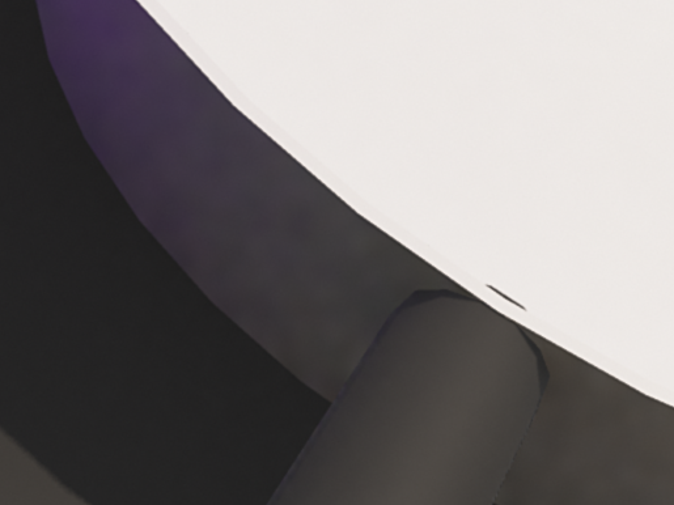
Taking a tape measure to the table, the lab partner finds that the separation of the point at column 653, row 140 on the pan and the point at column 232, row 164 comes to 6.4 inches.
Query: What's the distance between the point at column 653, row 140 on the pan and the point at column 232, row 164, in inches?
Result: From what you told me, 6.4 inches.
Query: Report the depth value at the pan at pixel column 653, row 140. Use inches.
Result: The depth is 24.1 inches.
